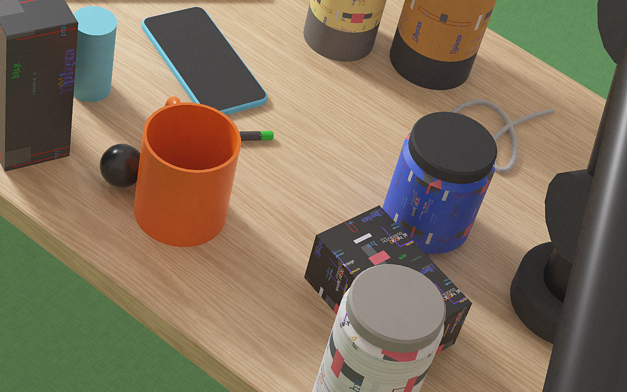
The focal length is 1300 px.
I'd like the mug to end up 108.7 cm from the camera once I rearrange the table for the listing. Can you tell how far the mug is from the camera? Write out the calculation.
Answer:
Actual size ~ 12.7 cm
Opposite edges: (170, 245), (198, 103)
Size in the image = sqrt((198 - 170)**2 + (245 - 103)**2) = 145 px
Distance = focal length * actual size / size in the image = 1300 * 12.7 / 145 = 113.9 cm
